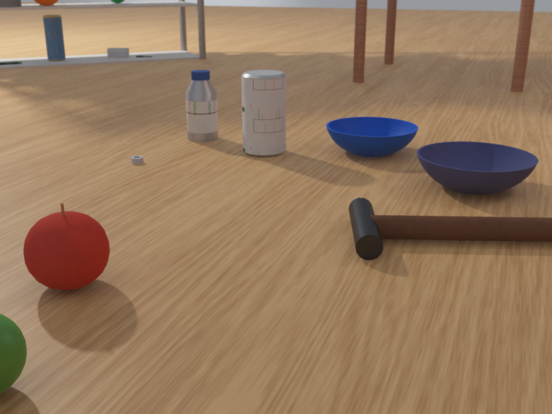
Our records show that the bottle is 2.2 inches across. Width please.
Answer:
2.2 inches
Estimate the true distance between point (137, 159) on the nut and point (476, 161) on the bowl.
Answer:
21.5 inches
